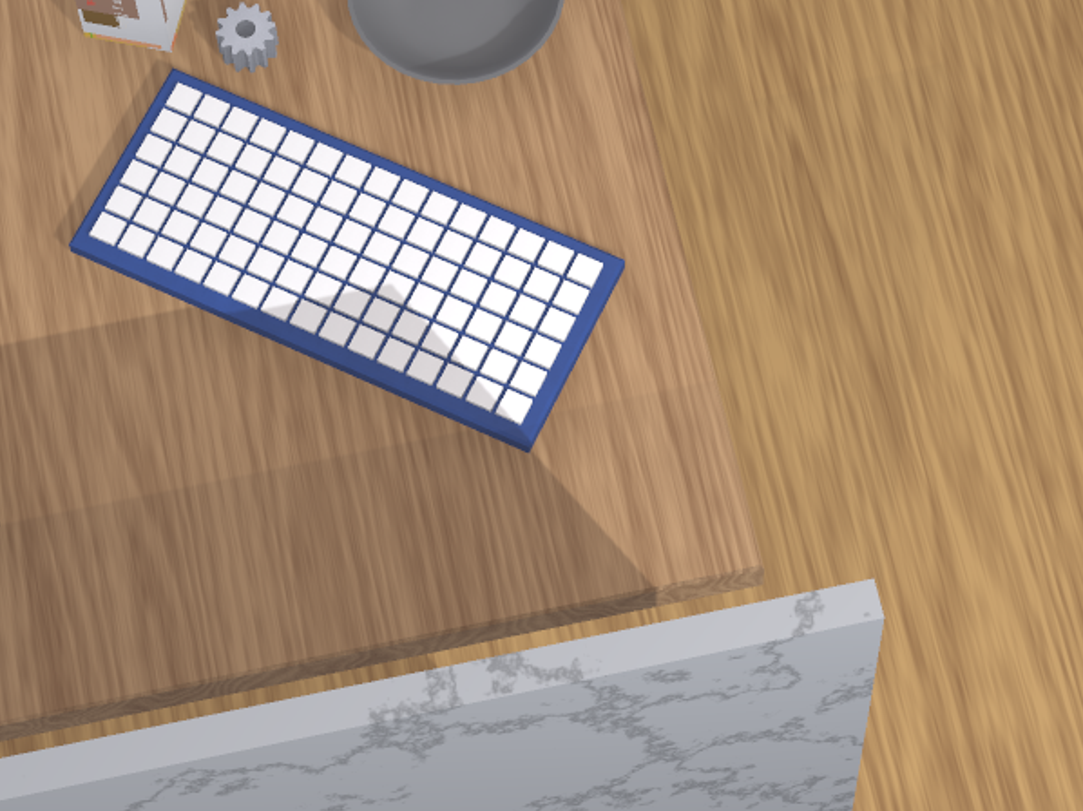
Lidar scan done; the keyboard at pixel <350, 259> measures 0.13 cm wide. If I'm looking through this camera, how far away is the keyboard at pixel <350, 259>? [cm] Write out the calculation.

0.13 cm can't be right, so I'll go by the picture.
Physical size: about 13.1 cm
Endpoints: (303, 354), (389, 160)
Size in pixels = sqrt((389 - 303)^2 + (354 - 160)^2) = 212 px
Focal length: about 3880 px
Depth = focal length * physical size / size in pixels = 3880 * 13.1 / 212 = 239.8 cm
